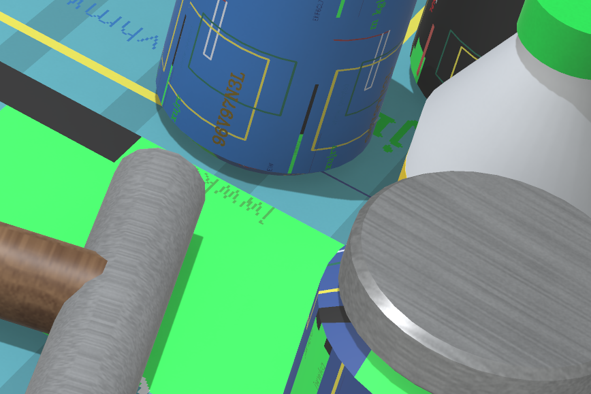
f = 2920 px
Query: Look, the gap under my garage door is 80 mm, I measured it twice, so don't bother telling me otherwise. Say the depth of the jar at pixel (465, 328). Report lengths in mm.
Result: 643
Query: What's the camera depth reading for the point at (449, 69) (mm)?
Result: 891
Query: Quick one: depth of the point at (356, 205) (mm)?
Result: 865
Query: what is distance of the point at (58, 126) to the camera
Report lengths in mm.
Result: 860
